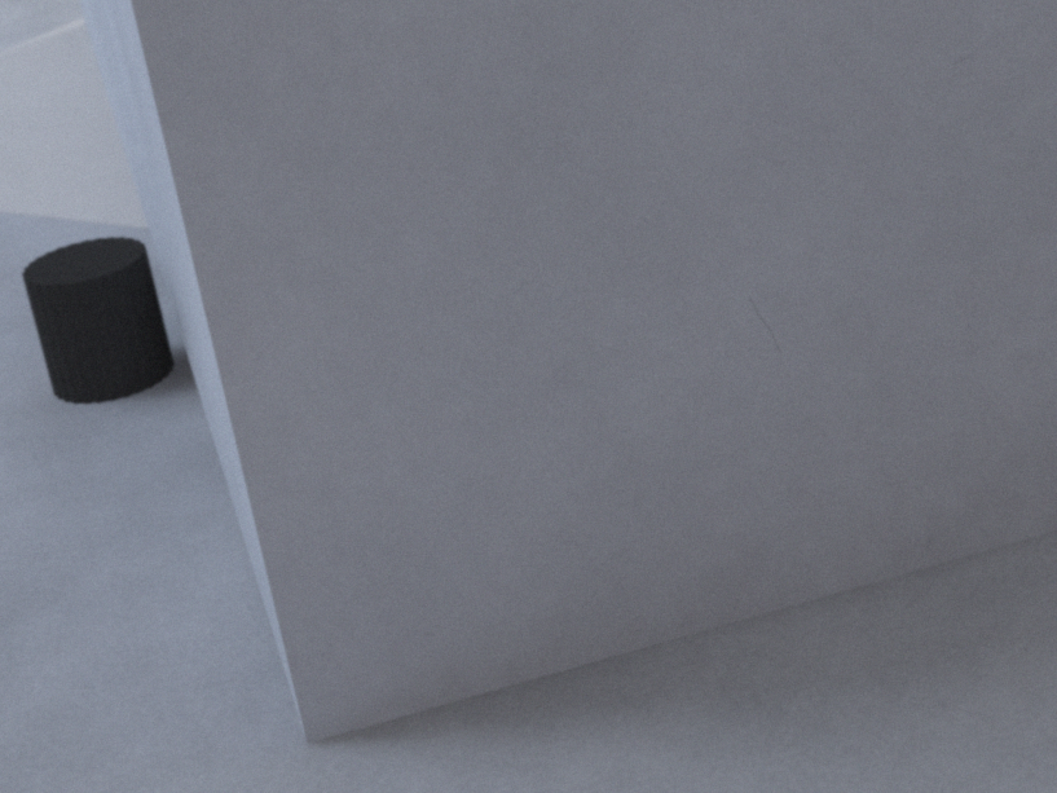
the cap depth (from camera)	404 mm
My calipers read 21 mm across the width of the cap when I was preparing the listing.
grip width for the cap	21 mm
